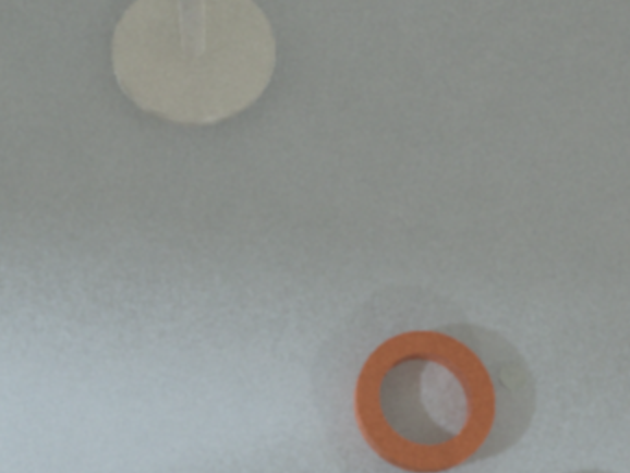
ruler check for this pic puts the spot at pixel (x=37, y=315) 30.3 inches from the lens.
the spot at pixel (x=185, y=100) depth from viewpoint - 32.3 inches
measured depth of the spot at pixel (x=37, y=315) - 30.3 inches
